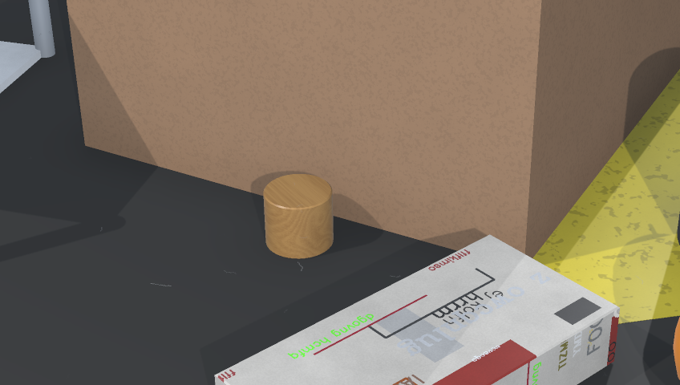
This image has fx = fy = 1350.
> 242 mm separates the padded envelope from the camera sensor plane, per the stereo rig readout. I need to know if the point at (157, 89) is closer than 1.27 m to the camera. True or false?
True.
